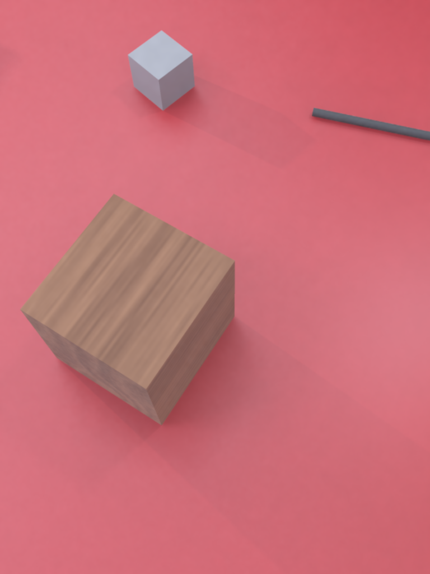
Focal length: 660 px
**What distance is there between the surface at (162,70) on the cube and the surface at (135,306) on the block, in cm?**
About 14.8 cm.

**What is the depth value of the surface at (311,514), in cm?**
About 26.9 cm.

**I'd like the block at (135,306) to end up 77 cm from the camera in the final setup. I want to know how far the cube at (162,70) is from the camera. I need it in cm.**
About 33.7 cm.

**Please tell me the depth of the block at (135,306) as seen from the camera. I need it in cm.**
About 24.7 cm.

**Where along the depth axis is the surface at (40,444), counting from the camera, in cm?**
About 28.3 cm.

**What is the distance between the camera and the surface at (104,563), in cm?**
About 26.3 cm.

